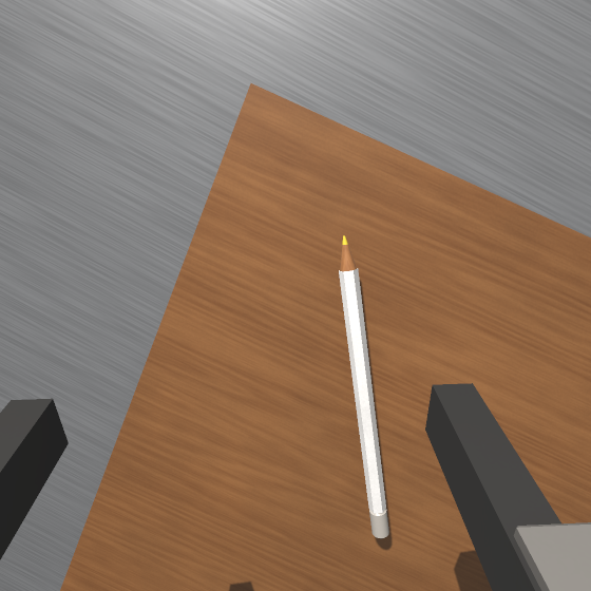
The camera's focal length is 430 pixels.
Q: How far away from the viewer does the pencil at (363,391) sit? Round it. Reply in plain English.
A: The pencil at (363,391) sits 0.18 metres from the camera.
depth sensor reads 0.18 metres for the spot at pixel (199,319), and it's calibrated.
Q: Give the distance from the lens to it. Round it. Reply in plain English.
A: The distance from the camera to the spot at pixel (199,319) is 0.18 metres.
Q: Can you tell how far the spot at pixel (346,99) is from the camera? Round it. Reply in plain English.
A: The spot at pixel (346,99) is at a depth of 0.16 metres.
